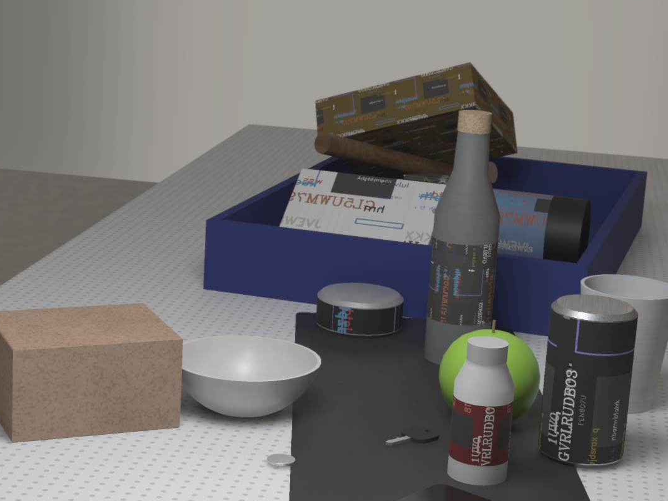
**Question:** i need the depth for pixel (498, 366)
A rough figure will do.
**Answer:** 112 centimeters

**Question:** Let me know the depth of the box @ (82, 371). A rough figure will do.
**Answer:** 117 centimeters

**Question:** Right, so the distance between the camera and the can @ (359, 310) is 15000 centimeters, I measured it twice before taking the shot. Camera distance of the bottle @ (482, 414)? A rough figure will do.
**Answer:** 112 centimeters

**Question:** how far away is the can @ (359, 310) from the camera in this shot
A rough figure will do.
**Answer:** It looks closer to 147 centimeters, so I'd double-check that 15000 centimeters.

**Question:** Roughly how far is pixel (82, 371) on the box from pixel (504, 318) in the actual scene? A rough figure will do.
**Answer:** 52 centimeters

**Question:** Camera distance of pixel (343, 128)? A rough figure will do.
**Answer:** 186 centimeters

